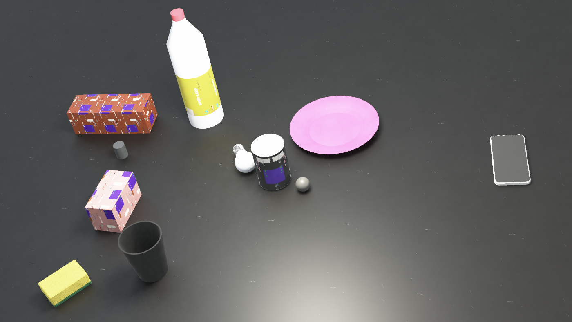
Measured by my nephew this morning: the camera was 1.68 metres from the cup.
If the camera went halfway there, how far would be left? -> 0.84 metres
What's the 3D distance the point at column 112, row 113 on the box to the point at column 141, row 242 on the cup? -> 0.45 metres
